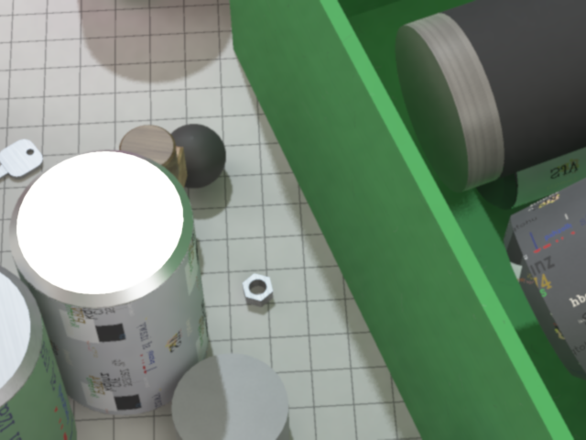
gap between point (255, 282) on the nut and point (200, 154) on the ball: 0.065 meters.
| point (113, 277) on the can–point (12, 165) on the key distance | 0.174 meters. |
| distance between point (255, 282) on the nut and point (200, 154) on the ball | 0.065 meters. |
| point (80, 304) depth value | 0.6 meters. |
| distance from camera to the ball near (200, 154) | 0.728 meters. |
